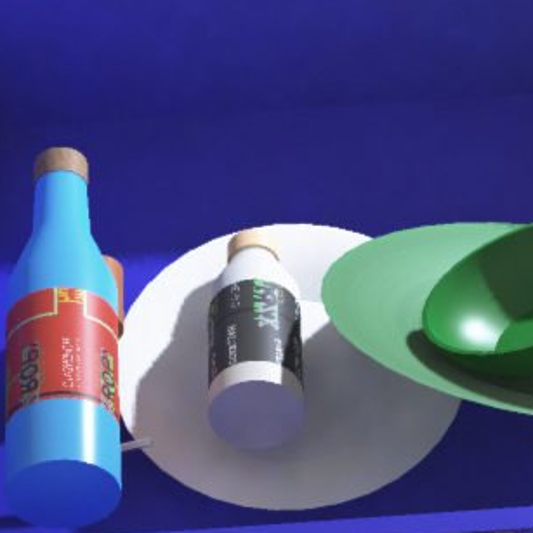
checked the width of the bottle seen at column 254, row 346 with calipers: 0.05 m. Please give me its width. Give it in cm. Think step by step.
Physical span ≈ 5.0 cm (from the question)
No estimate is needed, so the answer is 5.0 cm.
